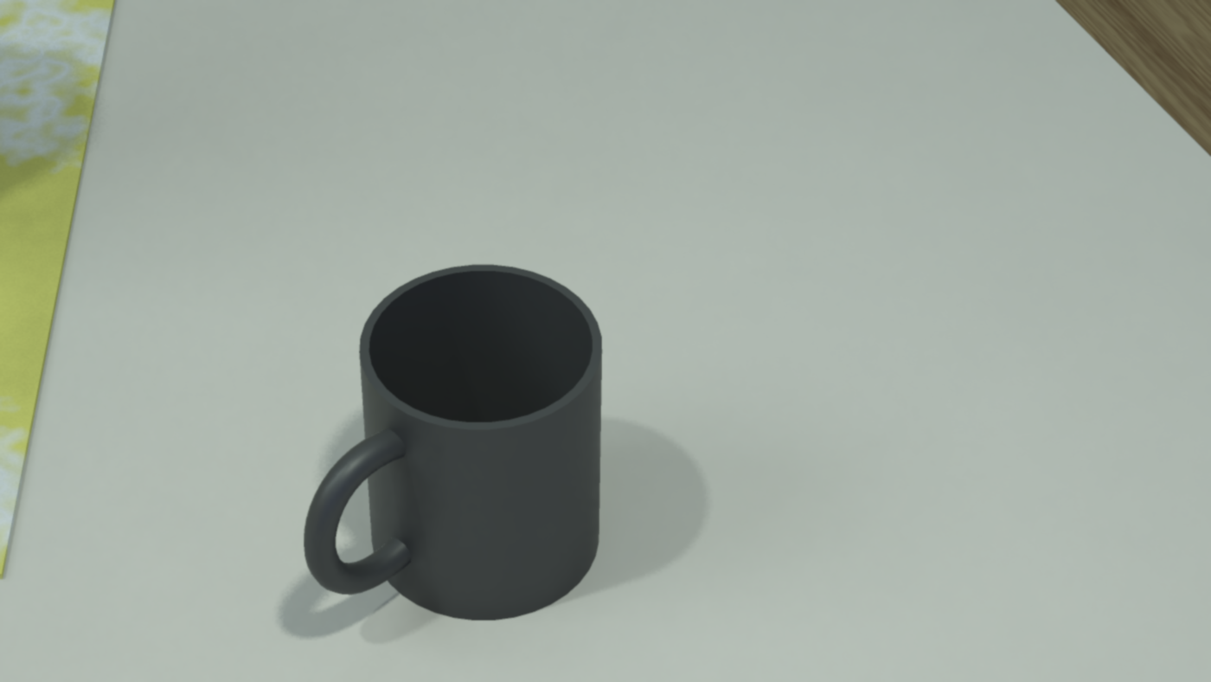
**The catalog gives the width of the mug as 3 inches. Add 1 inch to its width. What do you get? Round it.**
4 inches.

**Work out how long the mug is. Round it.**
~4 inches.

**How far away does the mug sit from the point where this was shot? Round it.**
~32 inches.

